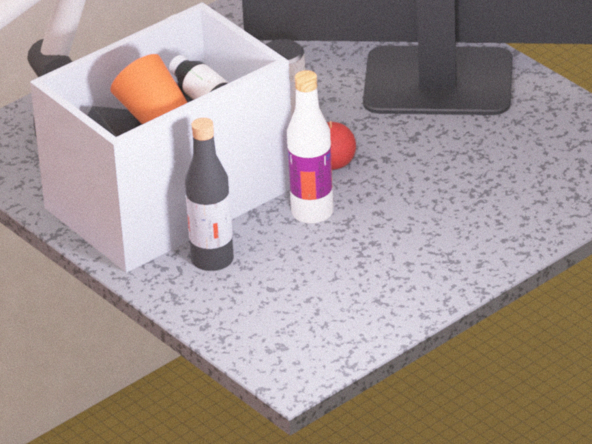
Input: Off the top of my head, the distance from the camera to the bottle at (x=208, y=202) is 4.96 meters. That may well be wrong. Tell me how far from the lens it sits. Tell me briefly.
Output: 4.23 meters.
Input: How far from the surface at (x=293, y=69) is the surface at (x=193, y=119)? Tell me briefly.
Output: It comes to 0.3 meters.
